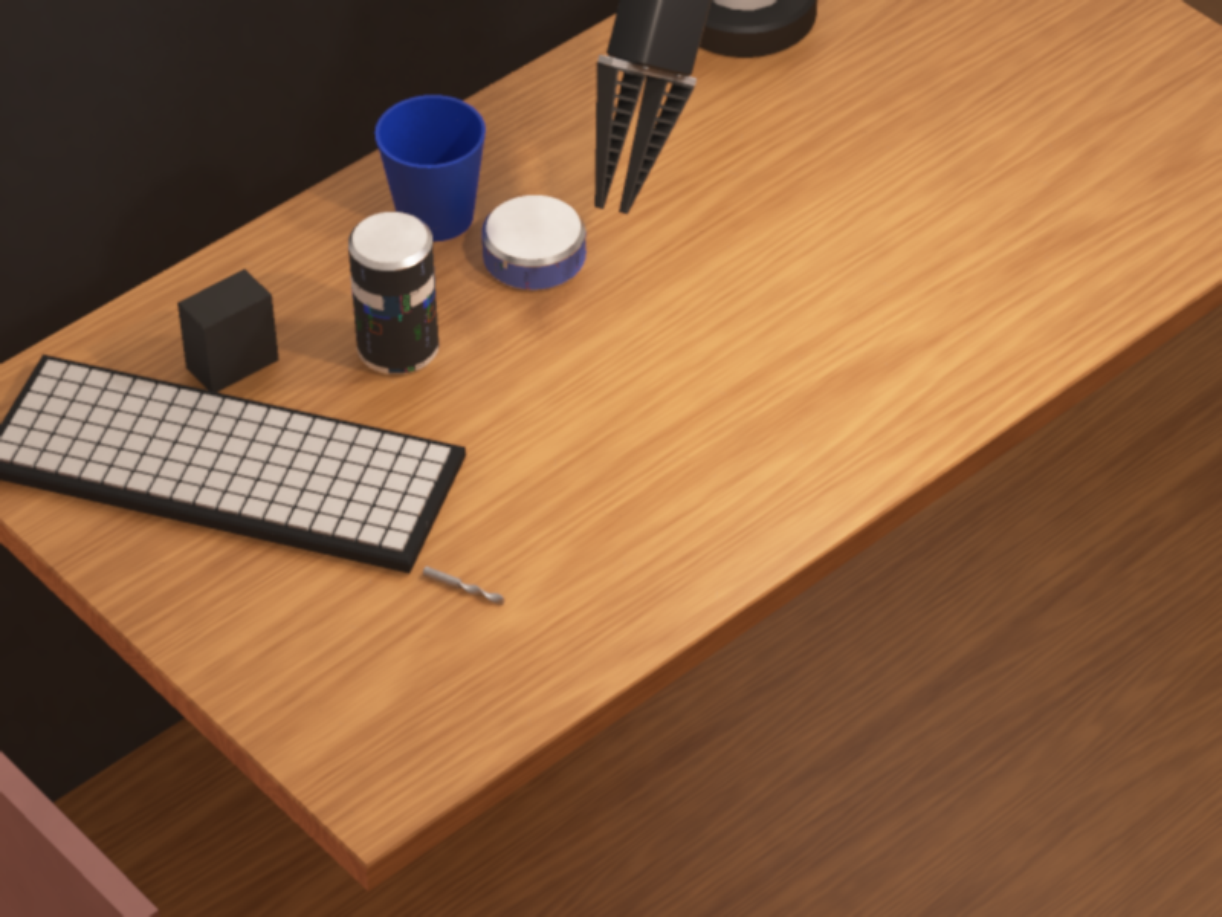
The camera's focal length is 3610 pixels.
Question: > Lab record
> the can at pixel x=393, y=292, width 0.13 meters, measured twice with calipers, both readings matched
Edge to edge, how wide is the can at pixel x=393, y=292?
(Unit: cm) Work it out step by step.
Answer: Actual size = 13.0 cm (from the question)
There's nothing to calculate: the width is 13.0 cm.
